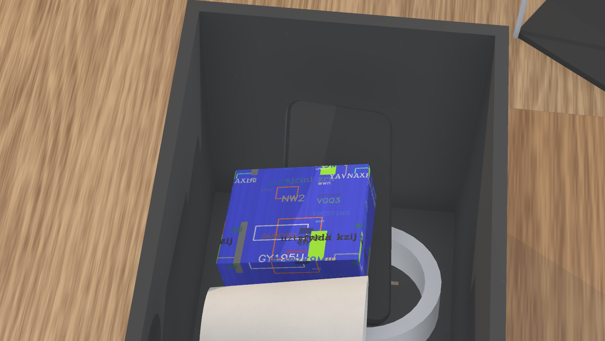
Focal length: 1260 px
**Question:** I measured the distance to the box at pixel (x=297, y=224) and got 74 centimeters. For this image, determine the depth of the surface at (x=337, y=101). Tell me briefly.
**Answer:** Depth: 84 centimeters.

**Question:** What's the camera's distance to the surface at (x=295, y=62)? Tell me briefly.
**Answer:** 81 centimeters from the camera.

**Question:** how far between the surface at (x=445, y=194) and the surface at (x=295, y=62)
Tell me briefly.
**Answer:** Straight line: 18 centimeters.

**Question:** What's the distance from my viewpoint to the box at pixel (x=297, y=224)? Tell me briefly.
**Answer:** Based on your figure, 74 centimeters.

